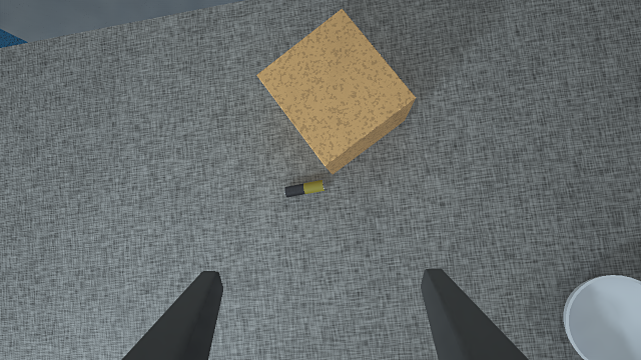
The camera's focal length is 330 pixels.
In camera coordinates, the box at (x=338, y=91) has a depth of 33.9 cm.
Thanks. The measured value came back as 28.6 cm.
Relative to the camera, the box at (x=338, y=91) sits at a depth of 28.6 cm.
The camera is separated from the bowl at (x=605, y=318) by 31.1 cm.
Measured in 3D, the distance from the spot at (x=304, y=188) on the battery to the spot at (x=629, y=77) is 34.9 cm.
